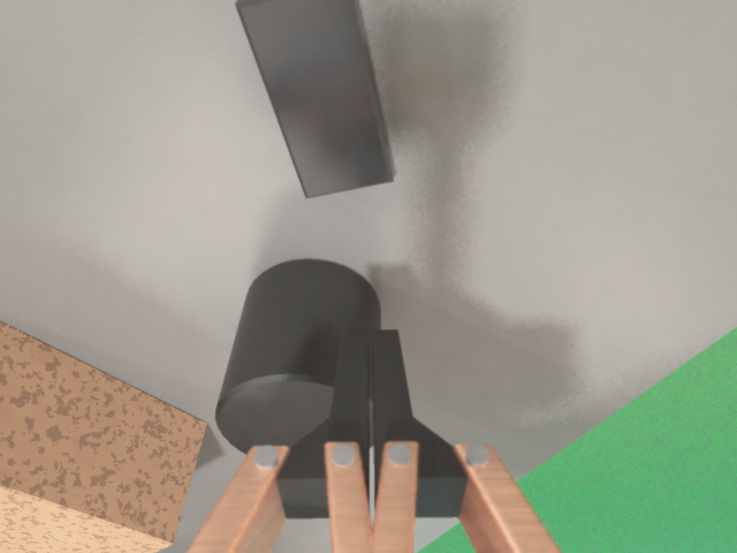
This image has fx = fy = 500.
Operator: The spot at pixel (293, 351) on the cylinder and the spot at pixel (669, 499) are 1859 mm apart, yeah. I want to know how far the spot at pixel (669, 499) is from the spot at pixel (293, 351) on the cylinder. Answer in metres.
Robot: 1.859
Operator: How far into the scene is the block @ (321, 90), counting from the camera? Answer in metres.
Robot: 0.105
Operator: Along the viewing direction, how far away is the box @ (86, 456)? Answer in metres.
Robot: 0.168
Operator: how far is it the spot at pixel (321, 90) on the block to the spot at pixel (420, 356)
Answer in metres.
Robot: 0.106
